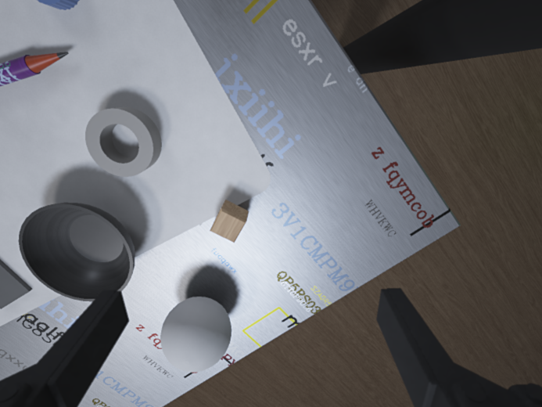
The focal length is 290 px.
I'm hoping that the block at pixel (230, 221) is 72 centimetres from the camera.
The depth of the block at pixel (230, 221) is 25 centimetres.
